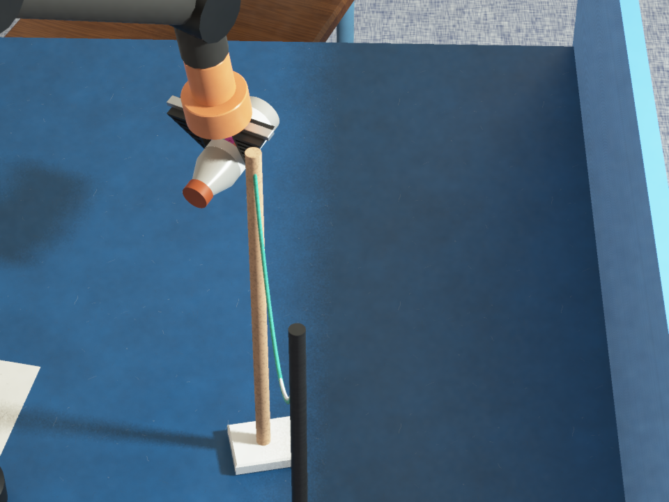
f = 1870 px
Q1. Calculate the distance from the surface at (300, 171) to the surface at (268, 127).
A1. 1 foot

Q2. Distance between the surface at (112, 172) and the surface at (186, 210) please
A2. 0.4 feet

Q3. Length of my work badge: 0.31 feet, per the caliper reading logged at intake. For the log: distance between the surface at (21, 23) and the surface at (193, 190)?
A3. 3.1 feet

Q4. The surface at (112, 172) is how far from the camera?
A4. 7.4 feet

